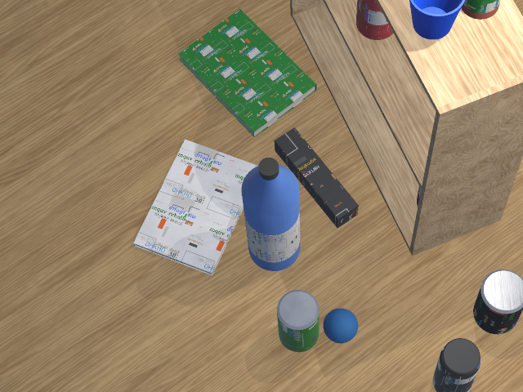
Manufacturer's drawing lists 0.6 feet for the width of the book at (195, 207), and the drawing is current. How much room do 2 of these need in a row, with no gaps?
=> That comes to 1.2 feet.
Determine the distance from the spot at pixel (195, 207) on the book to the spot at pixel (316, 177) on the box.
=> It comes to 0.9 feet.
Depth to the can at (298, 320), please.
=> That's 7.8 feet.
